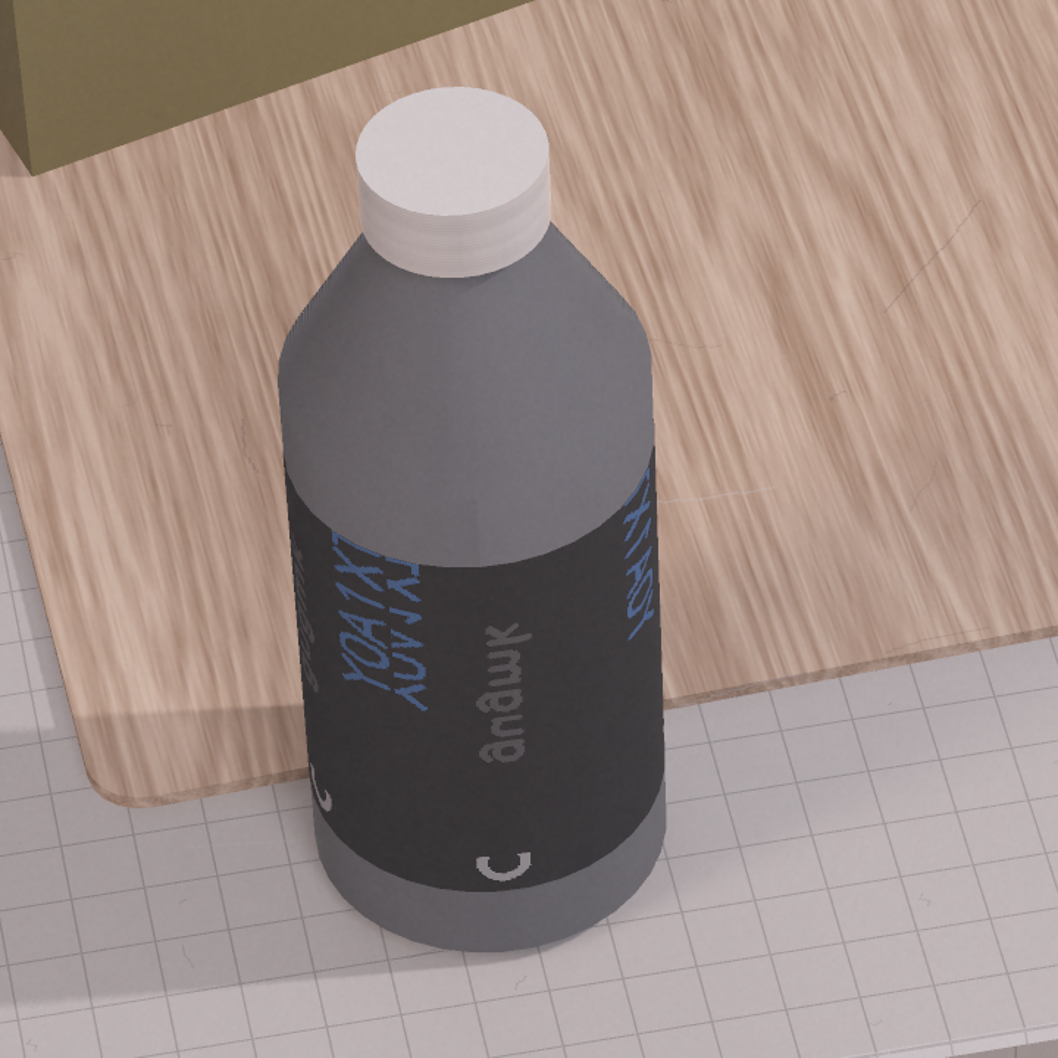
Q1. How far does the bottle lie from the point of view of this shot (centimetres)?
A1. roughly 115.2 centimeters

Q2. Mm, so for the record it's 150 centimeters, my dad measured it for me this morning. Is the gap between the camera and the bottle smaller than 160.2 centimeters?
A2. yes

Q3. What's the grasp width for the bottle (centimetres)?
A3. roughly 7.6 centimeters

